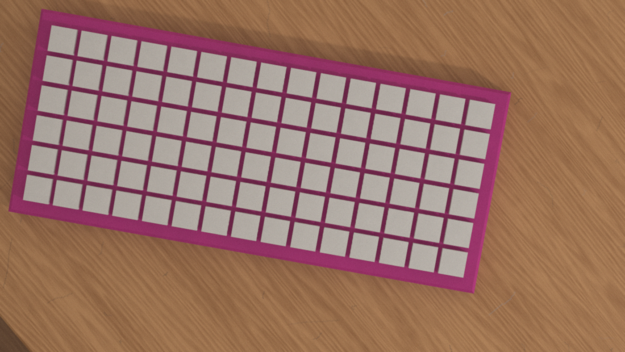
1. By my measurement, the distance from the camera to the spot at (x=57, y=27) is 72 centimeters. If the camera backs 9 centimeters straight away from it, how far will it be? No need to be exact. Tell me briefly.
It works out to 81 centimeters.
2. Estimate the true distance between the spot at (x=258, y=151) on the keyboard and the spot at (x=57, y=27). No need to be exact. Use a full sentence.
The 3D distance between the spot at (x=258, y=151) on the keyboard and the spot at (x=57, y=27) comes to 18 centimeters.
